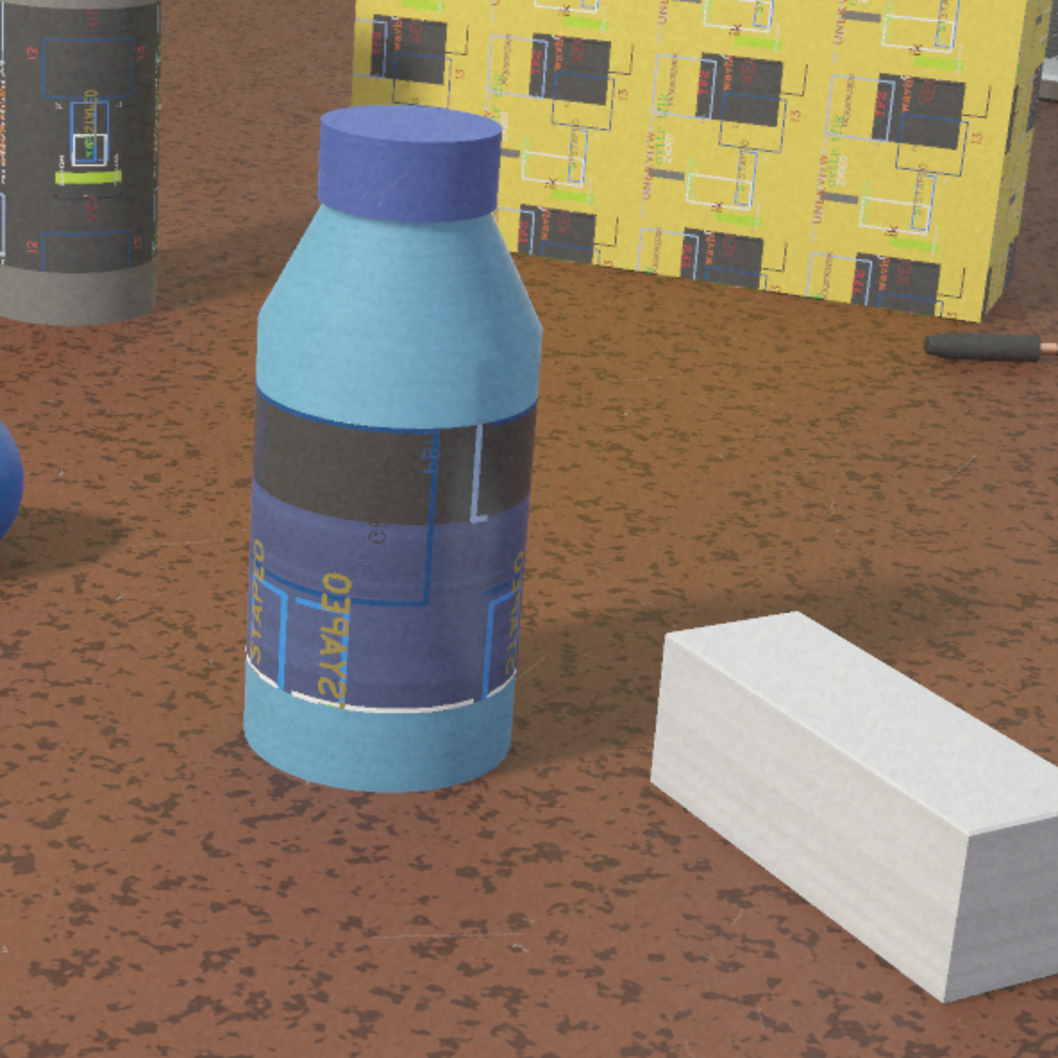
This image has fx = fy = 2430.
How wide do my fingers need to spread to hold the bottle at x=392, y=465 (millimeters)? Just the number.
47
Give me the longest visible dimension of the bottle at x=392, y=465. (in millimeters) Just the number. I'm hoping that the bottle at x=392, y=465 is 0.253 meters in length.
116
